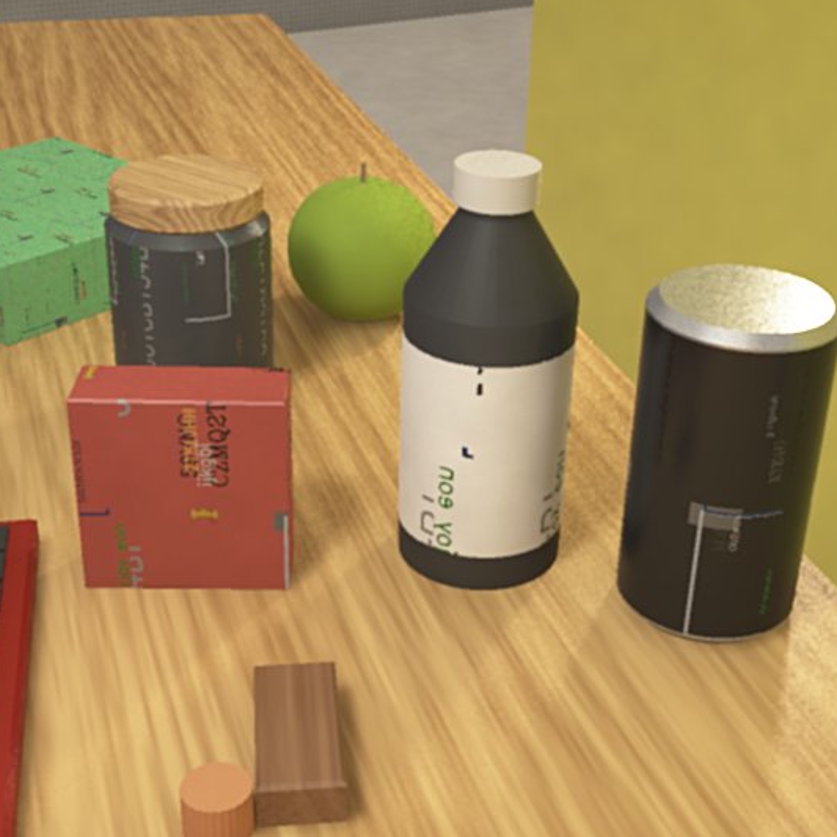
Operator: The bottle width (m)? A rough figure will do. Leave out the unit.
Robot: 0.06
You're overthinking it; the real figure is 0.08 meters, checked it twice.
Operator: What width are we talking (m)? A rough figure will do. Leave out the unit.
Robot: 0.08
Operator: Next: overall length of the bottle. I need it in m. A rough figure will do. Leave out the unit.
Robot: 0.21
